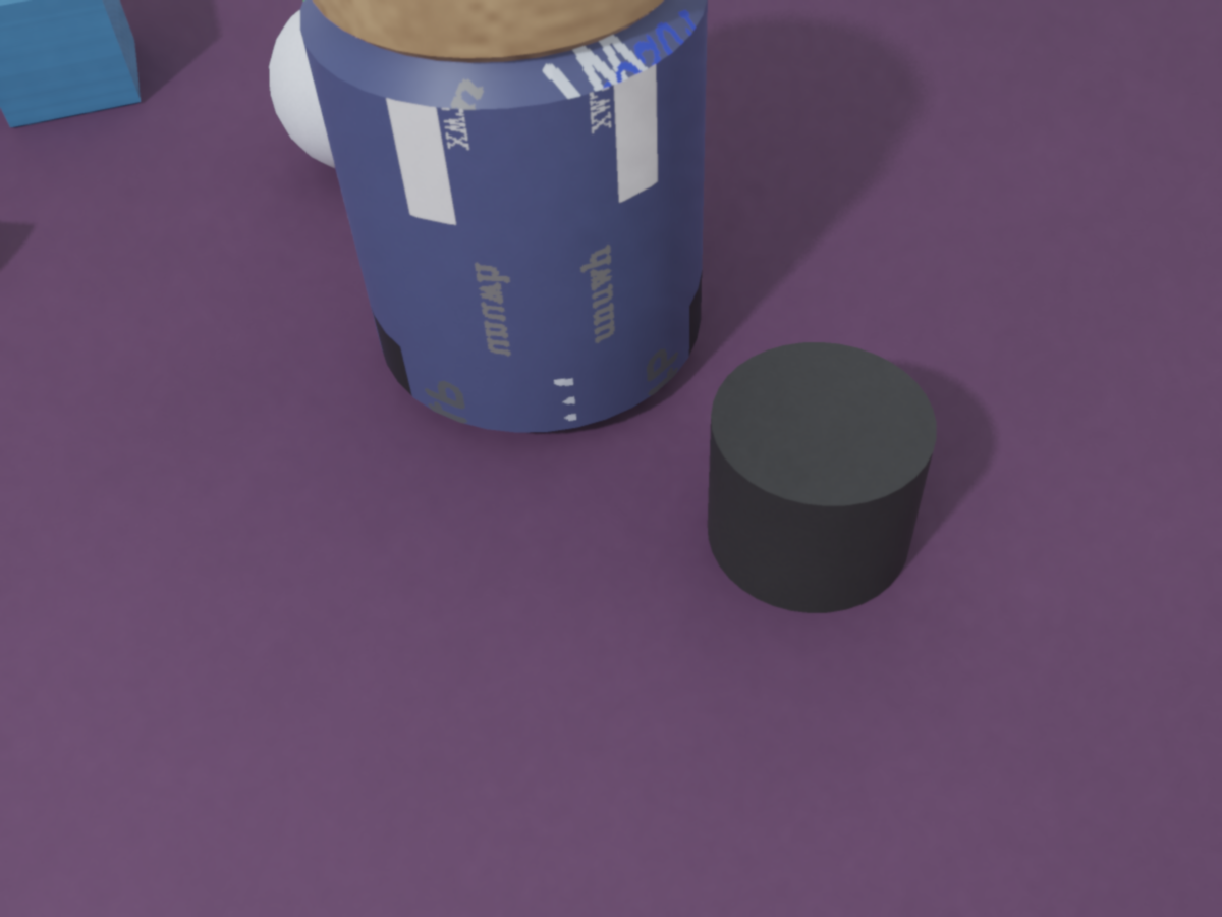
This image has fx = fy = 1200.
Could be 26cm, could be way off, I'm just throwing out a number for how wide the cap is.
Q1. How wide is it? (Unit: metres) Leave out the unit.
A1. 0.036

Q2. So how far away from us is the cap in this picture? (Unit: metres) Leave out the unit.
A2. 0.195

